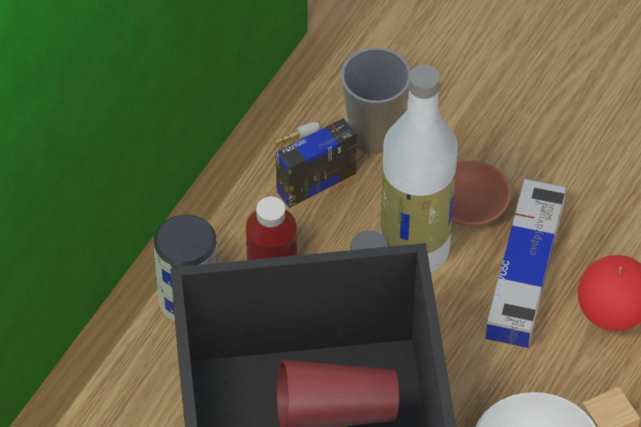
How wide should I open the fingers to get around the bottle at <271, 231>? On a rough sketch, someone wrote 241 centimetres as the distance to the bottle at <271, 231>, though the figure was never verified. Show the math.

Distance ≈ 275.8 cm
Edges: (246, 228), (295, 228)
Apparent size = 295 - 246 = 49 px
Focal length ≈ 2610 px
True size = distance · apparent size / focal length = 275.8 · 49 / 2610 = 5.2 cm
